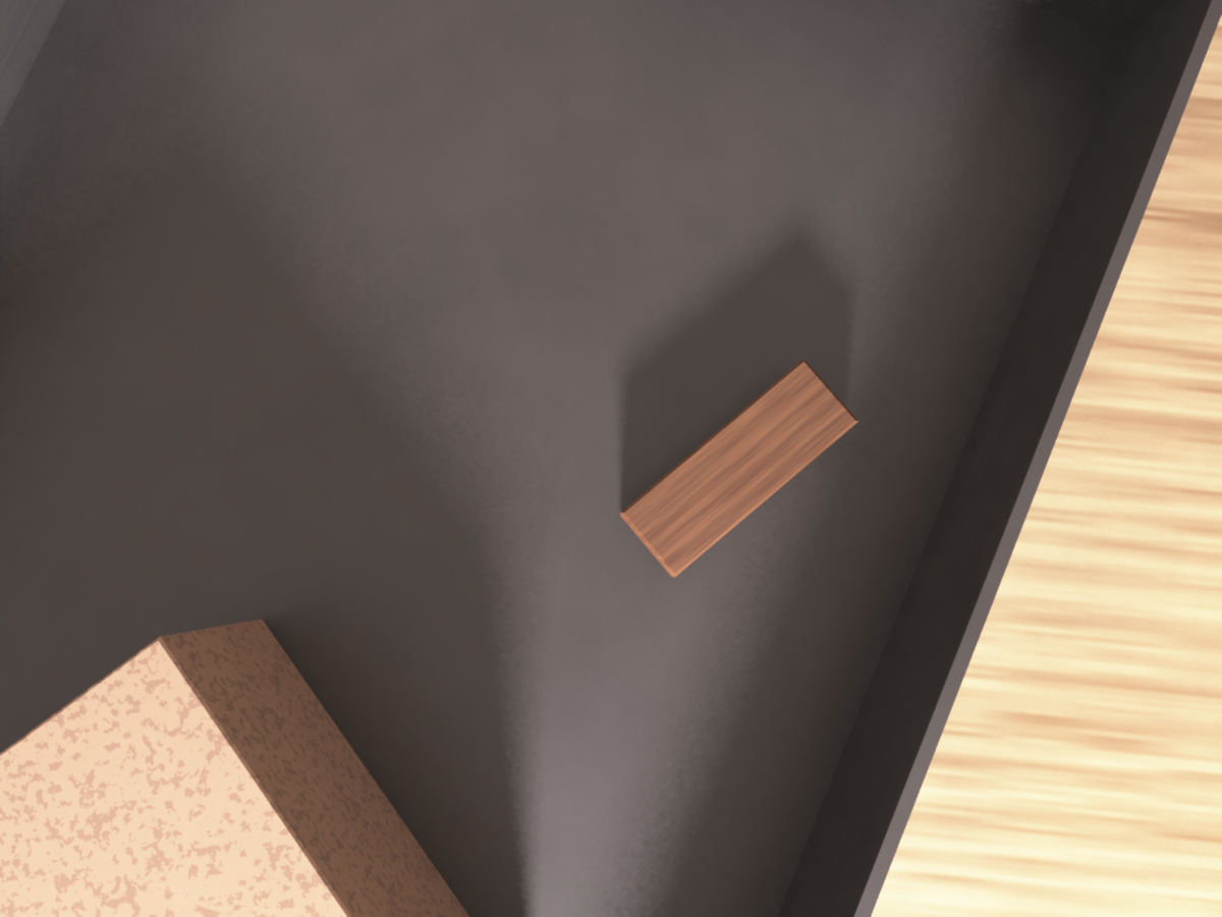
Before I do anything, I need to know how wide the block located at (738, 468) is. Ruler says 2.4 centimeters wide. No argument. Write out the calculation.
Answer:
Actual size = 2.4 cm (from the question)
So the width is 2.4 cm.
